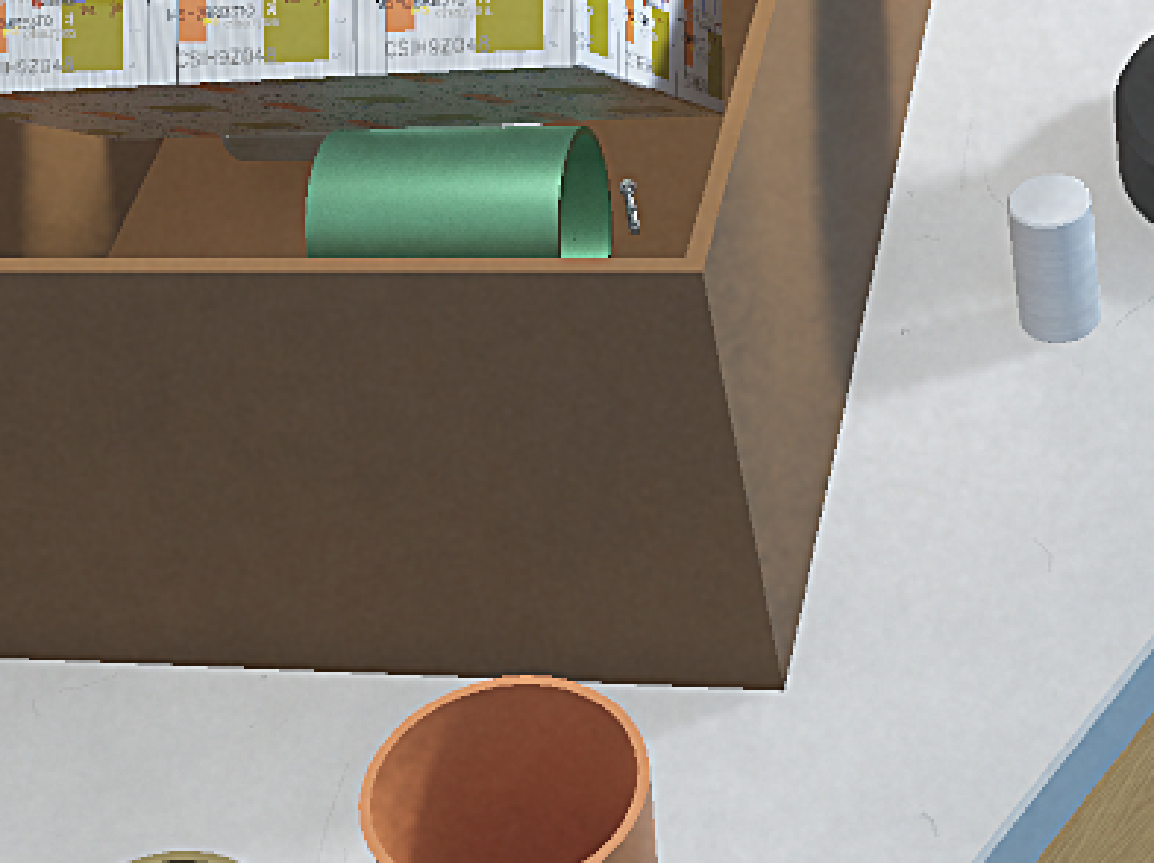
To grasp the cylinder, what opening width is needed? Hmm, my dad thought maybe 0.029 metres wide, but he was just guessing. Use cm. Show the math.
Depth ~ 102.7 cm
Endpoints: (1015, 262), (1094, 255)
Size in pixels = sqrt((1094 - 1015)**2 + (262 - 255)**2) = 79 px
Focal length ~ 3110 px
Real size = depth * size in pixels / focal length = 102.7 * 79 / 3110 = 2.6 cm
